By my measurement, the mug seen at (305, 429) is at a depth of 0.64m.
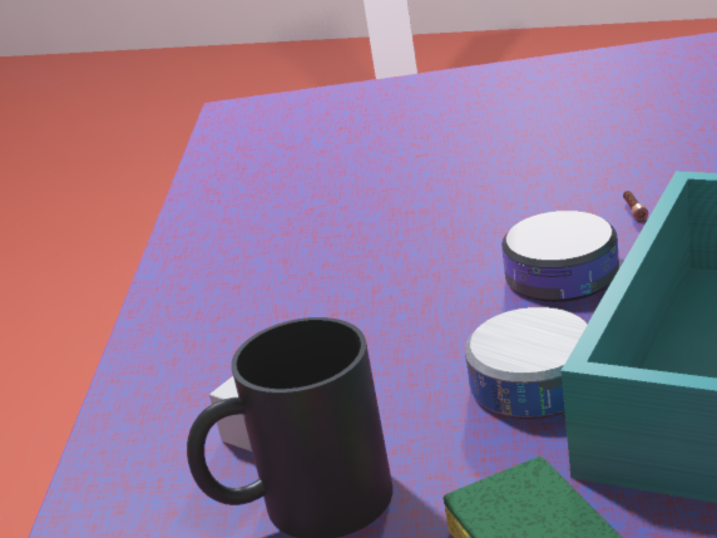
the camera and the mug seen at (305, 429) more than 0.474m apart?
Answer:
yes
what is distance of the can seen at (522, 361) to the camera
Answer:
approximately 0.74m
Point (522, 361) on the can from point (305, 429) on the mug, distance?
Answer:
approximately 0.167m
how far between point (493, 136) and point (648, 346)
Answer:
approximately 0.422m
